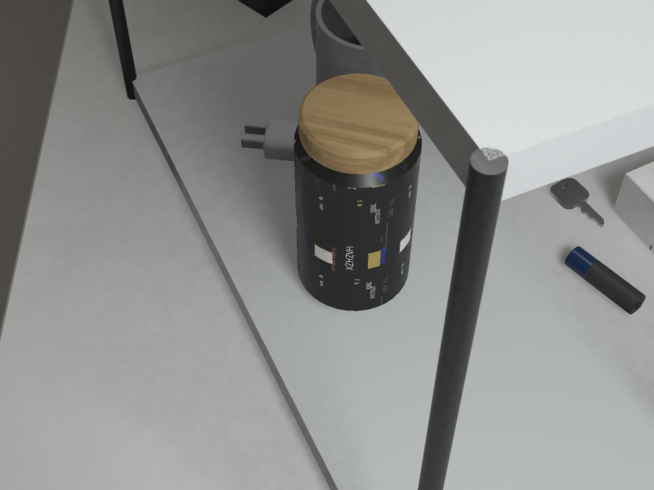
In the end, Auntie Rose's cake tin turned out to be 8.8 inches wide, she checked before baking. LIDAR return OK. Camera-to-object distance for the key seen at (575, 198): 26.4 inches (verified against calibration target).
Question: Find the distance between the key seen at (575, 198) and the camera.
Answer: 26.4 inches

